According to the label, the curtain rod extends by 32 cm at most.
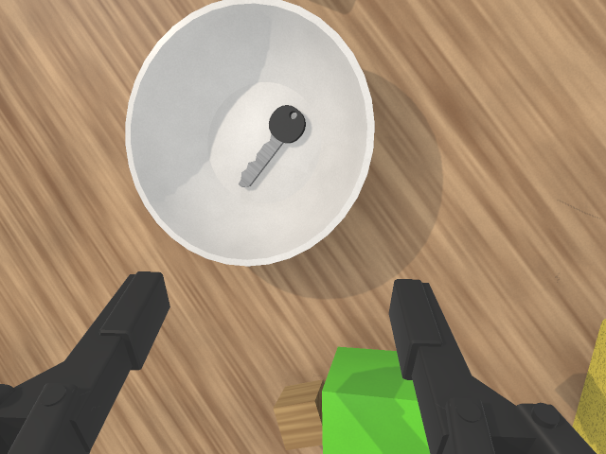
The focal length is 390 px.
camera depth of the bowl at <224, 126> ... 20.8 cm.
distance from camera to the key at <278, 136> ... 19.8 cm.
